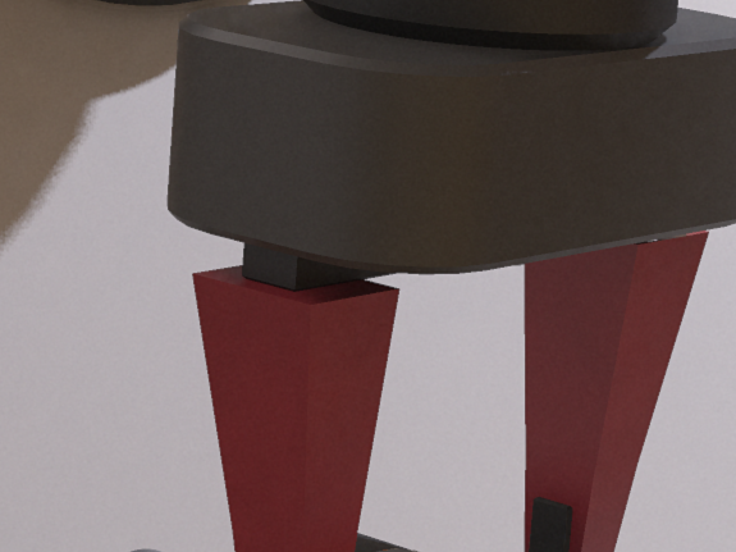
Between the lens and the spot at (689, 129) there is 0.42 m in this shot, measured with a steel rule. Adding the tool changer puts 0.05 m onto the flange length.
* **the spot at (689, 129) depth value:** 0.42 m
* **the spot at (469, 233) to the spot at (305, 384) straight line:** 0.03 m
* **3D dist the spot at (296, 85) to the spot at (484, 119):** 0.02 m
